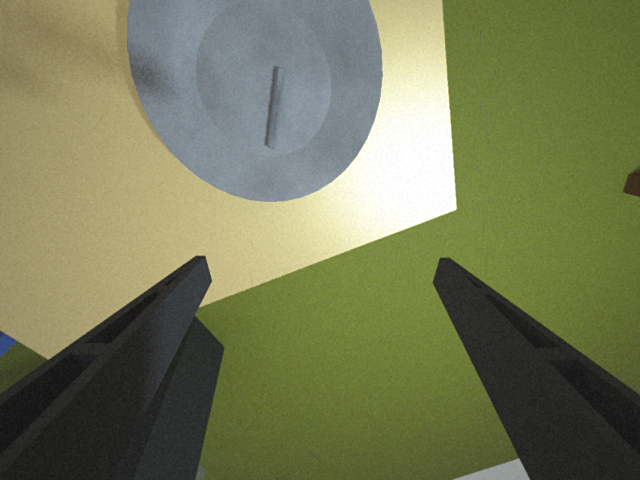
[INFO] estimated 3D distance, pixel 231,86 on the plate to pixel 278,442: 248.6 cm
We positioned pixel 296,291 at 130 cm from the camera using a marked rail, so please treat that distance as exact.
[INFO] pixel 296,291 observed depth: 130 cm
